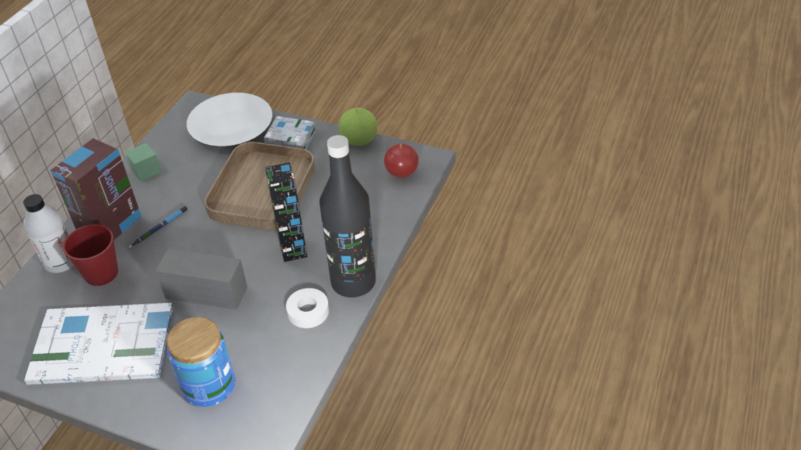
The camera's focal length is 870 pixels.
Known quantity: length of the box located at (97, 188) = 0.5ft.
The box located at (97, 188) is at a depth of 4.3ft.
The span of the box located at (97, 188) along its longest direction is 0.5ft.
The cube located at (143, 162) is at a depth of 4.7ft.
